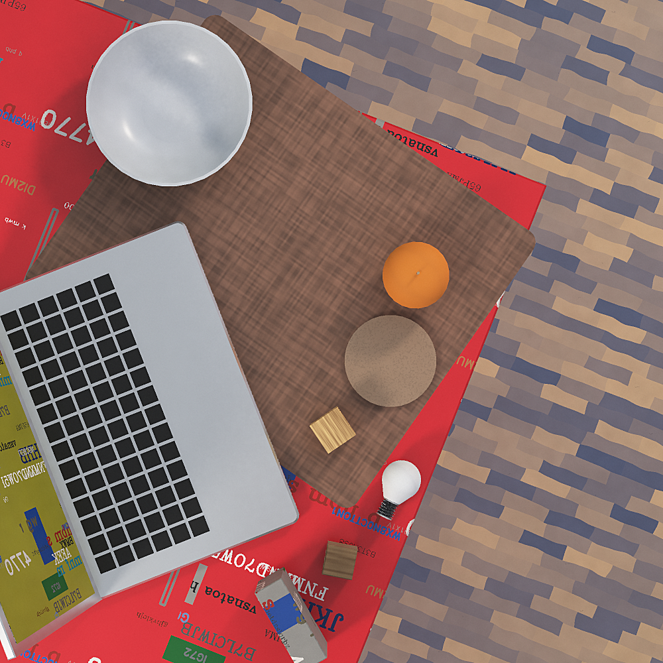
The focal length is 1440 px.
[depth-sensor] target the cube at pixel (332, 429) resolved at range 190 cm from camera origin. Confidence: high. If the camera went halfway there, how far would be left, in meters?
It works out to 0.95 meters.
